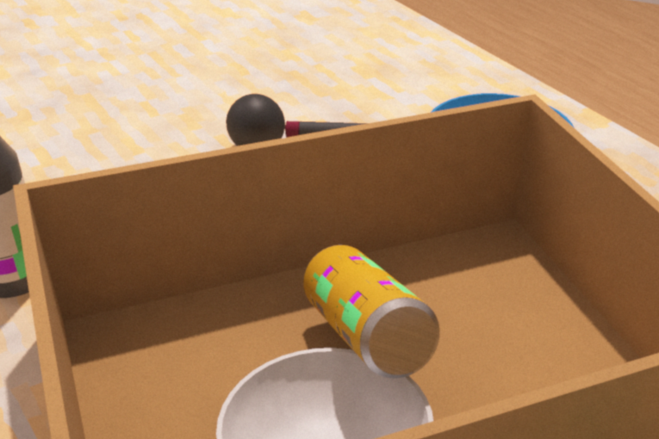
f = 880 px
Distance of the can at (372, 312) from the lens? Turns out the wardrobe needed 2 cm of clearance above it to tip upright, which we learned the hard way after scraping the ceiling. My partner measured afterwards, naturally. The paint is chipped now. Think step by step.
Real size ≈ 5.0 cm
Opposite edges: (342, 337), (397, 282)
Size in pixels = sqrt((397 - 342)^2 + (337 - 282)^2) = 78 px
Depth = focal length * real size / size in pixels = 880 * 5.0 / 78 = 56.4 cm
